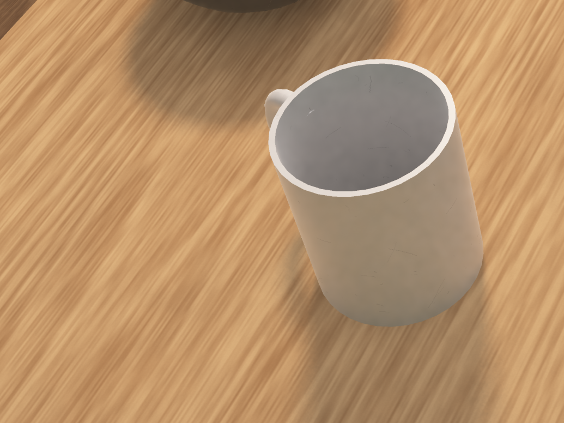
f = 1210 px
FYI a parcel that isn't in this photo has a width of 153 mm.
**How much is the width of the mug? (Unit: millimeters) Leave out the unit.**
81

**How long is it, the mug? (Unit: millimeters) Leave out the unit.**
126

